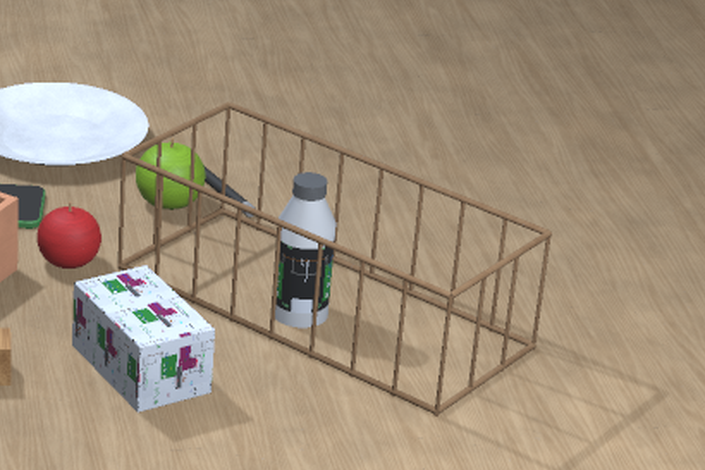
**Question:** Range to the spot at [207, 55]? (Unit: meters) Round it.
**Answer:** 2.7

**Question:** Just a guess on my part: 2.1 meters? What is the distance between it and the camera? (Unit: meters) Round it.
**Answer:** 2.7

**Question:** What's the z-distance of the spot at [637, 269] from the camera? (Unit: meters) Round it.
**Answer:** 2.3

